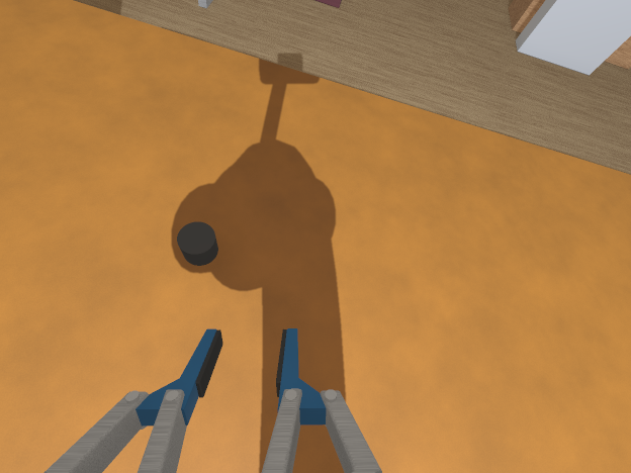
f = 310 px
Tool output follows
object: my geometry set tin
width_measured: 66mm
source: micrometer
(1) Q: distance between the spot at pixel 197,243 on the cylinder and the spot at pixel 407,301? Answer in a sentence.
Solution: From the spot at pixel 197,243 on the cylinder to the spot at pixel 407,301 it is 188mm.
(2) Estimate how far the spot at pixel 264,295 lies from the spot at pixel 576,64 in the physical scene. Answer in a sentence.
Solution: Measured point to point, the spot at pixel 576,64 and the spot at pixel 264,295 are 2399mm apart.
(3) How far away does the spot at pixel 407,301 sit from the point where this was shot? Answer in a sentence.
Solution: The distance from the camera to the spot at pixel 407,301 is 281mm.
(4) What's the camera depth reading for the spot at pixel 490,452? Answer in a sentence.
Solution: The range from the camera to the spot at pixel 490,452 is 238mm.
